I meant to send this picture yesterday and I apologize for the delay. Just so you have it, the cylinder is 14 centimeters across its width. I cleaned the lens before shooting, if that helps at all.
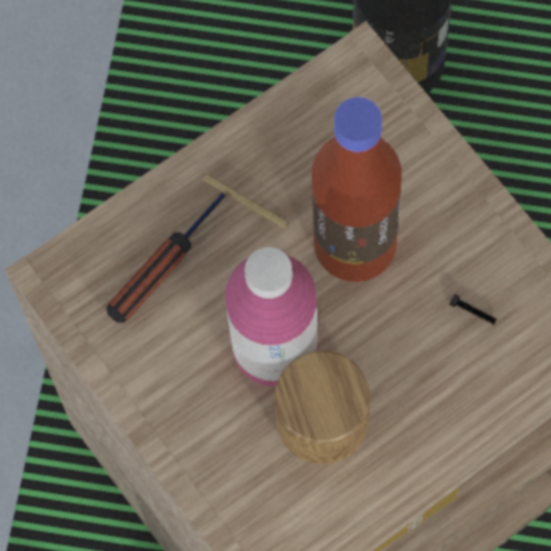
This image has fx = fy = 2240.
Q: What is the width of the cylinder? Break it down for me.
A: Real span = 14.0 cm (as stated)
No estimate is needed, so the answer is 14.0 cm.
